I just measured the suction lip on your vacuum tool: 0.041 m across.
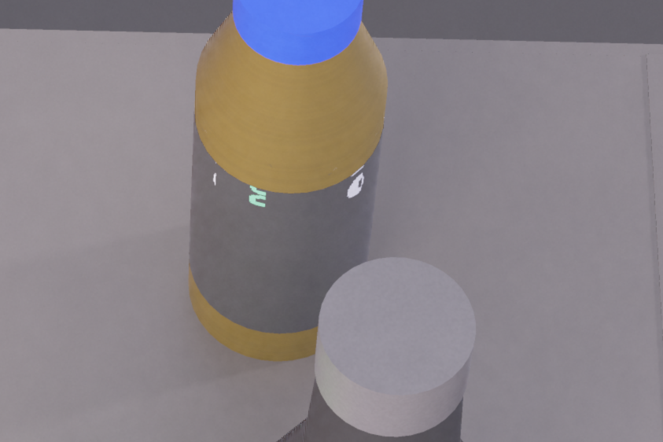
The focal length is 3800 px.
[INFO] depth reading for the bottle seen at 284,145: 0.892 m
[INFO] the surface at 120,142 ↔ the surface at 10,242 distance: 0.042 m
